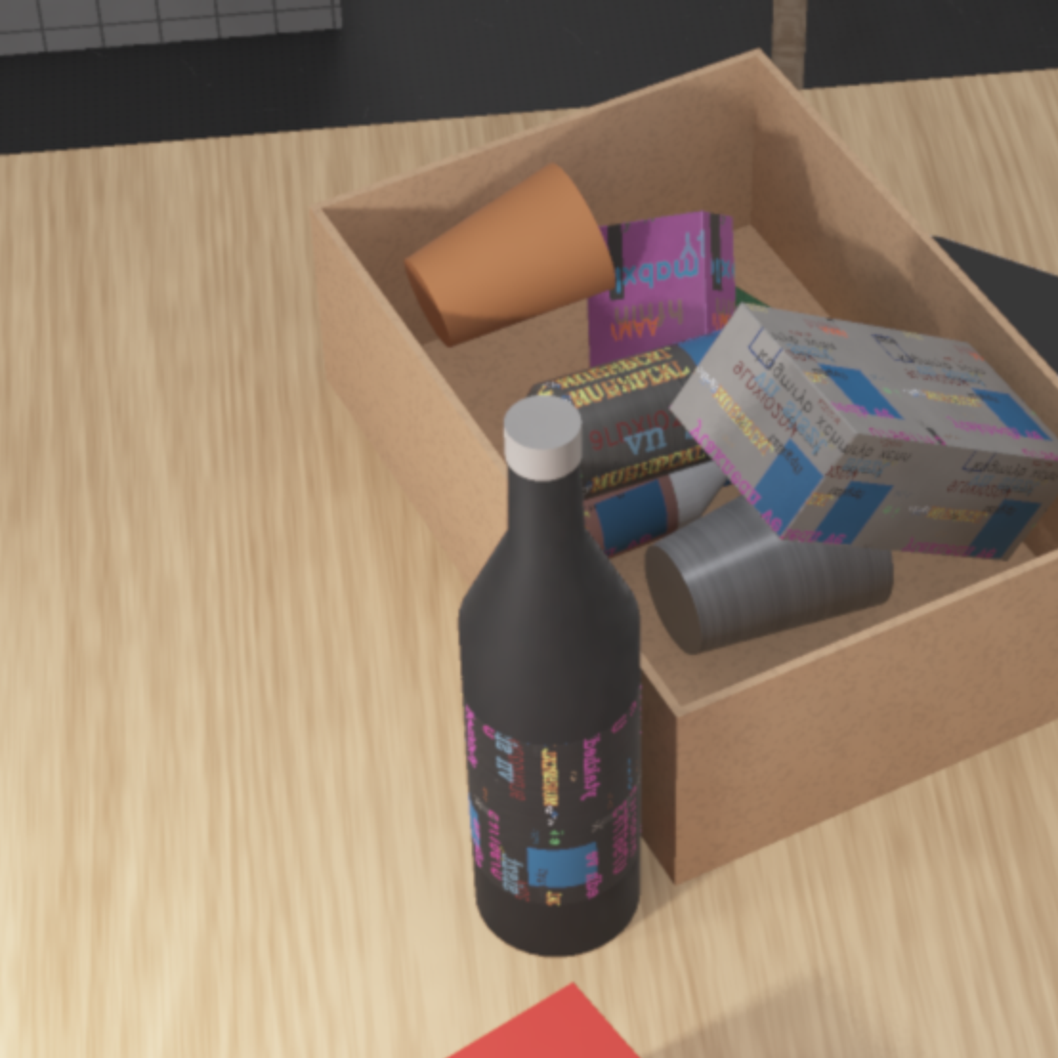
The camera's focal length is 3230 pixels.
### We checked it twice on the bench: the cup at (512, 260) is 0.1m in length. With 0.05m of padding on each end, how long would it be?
That would be 0.2m.

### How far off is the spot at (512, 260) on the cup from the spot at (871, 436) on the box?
Straight line: 0.26m.

